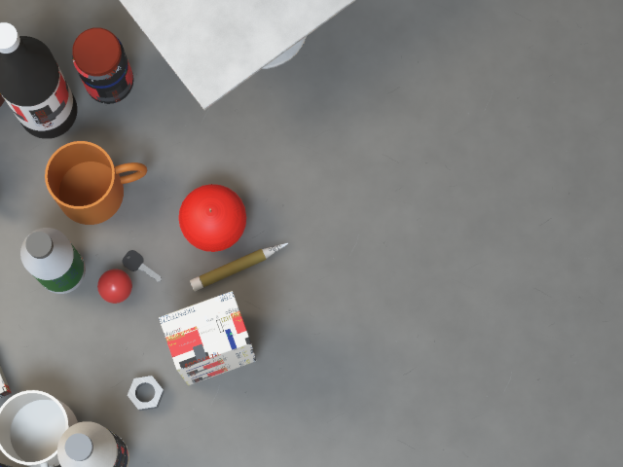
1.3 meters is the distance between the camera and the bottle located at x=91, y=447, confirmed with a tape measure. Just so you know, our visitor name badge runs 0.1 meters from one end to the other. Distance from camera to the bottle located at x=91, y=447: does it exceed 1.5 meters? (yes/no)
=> No.
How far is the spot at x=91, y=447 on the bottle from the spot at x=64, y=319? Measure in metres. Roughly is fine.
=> 0.2 meters.
